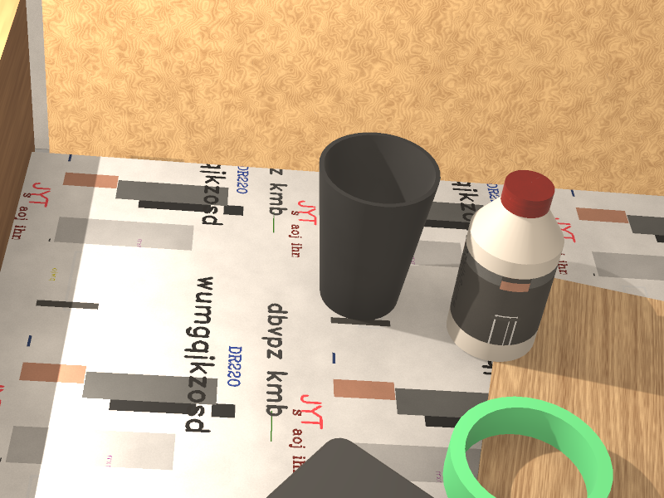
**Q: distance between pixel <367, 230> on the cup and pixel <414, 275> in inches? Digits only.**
4.4

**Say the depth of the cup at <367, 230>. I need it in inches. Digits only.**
29

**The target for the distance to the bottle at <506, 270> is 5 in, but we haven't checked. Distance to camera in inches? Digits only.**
28.7

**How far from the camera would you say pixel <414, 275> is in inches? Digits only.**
32.9

